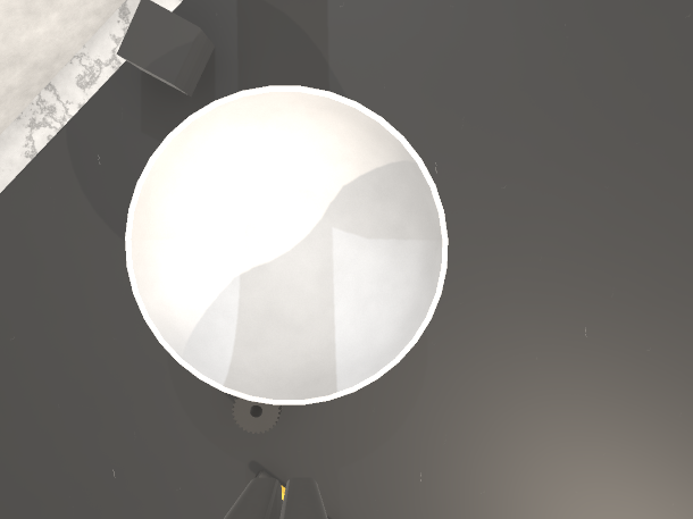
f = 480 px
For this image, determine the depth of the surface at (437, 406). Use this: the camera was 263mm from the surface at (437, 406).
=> 263mm from the camera.
